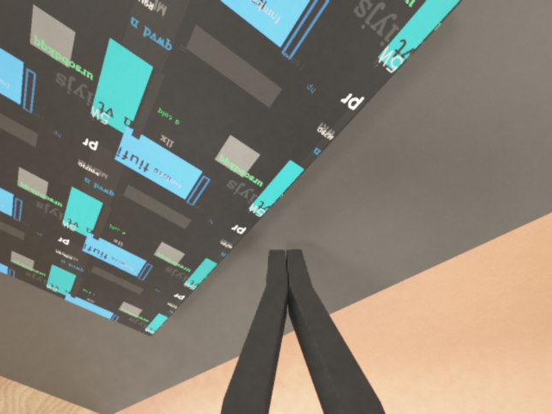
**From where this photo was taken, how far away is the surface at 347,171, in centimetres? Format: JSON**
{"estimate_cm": 13.7}

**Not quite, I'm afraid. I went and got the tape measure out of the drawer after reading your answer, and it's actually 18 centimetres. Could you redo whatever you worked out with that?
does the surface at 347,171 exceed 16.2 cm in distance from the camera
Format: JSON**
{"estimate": true}

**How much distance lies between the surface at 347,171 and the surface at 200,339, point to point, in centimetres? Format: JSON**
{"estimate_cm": 26.9}

